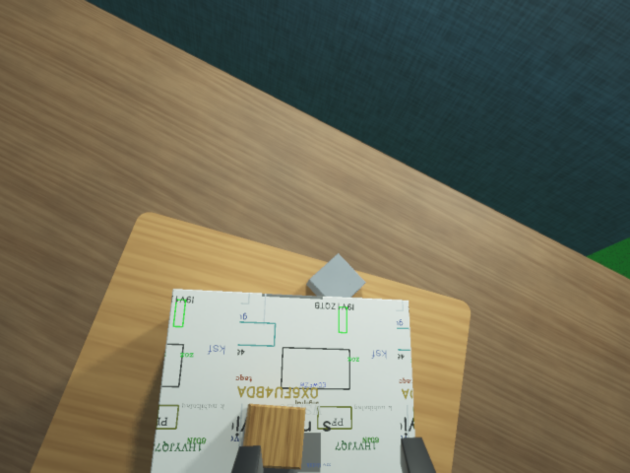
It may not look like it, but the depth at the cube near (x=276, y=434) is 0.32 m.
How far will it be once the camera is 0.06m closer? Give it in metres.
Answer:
0.26m
